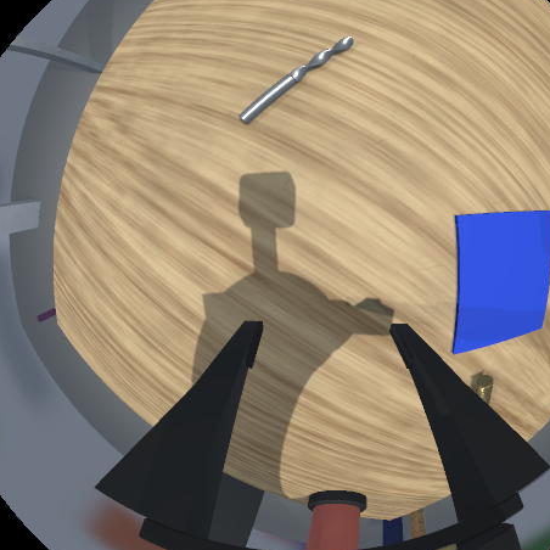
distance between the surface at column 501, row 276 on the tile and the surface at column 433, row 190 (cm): 8.1
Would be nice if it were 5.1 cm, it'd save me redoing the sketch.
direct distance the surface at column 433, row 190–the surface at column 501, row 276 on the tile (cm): 8.1
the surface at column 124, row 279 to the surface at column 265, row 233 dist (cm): 15.7
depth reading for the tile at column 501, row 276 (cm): 10.4
